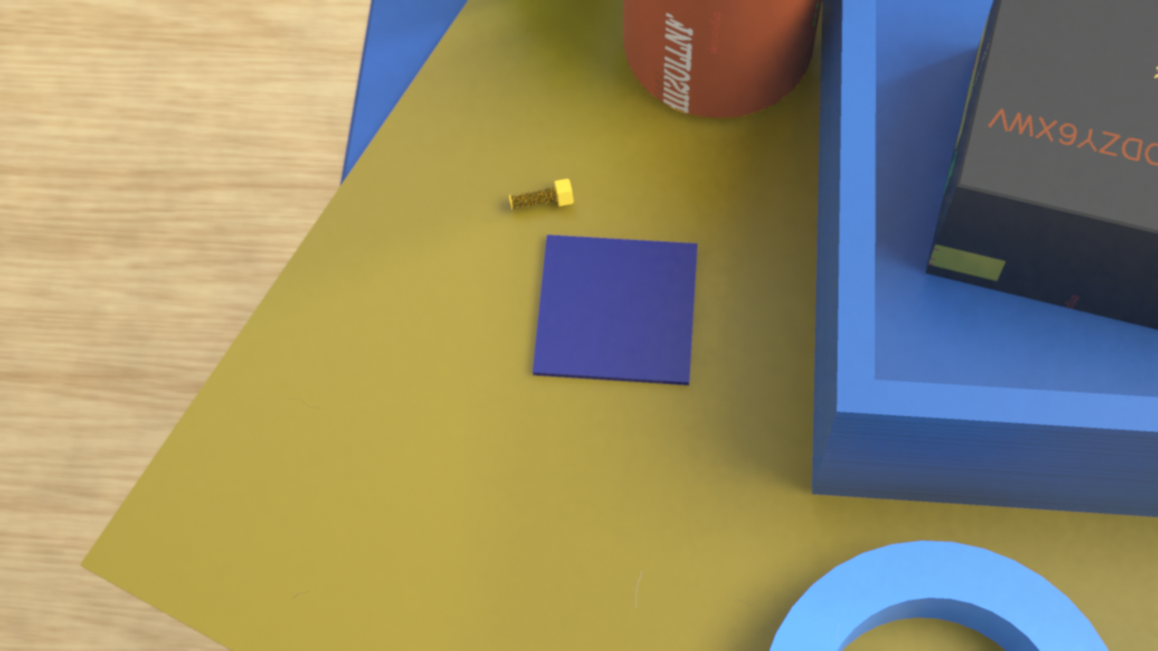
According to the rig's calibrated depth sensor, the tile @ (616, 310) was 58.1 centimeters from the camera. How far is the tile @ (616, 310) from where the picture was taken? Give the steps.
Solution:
Depth ≈ 58.1 cm (from the question)
No estimate is needed, so the answer is 58.1 cm.
